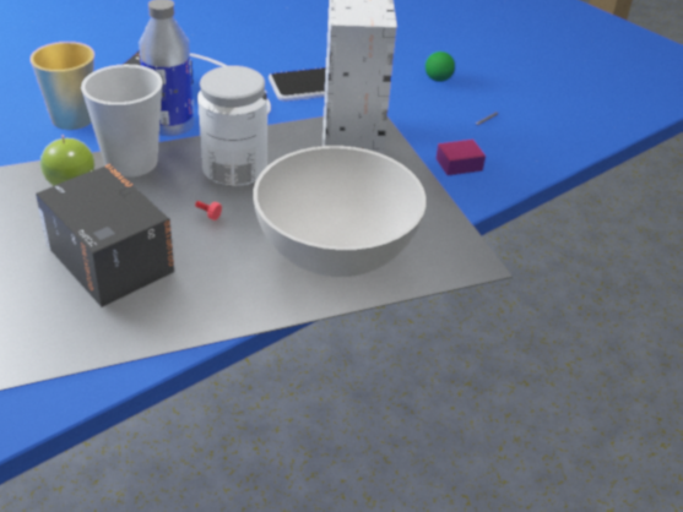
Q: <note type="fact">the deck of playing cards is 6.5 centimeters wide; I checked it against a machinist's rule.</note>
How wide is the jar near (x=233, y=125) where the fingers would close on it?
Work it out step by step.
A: Distance ≈ 95.3 cm
Opposite edges: (200, 126), (266, 126)
Size in the image = 266 - 200 = 66 px
Focal length ≈ 850 px
Actual size = distance × size in the image / focal length = 95.3 × 66 / 850 = 7.4 cm
